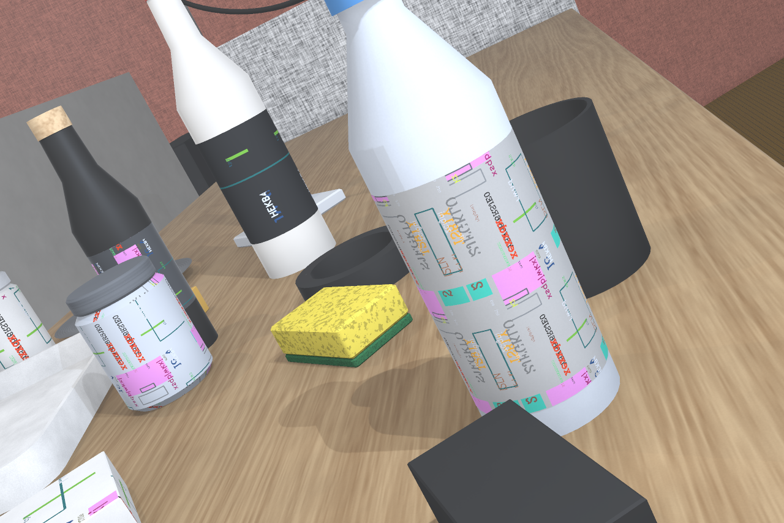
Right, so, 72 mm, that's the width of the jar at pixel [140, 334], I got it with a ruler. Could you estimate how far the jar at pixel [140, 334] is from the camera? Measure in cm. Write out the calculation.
Actual size = 7.2 cm (from the question)
Edges: (98, 360), (184, 309)
Size in pixels = √((184 - 98)² + (360 - 309)²) = 100 px
Focal length ≈ 830 px
Distance = focal length · actual size / size in pixels = 830 · 7.2 / 100 = 59.8 cm
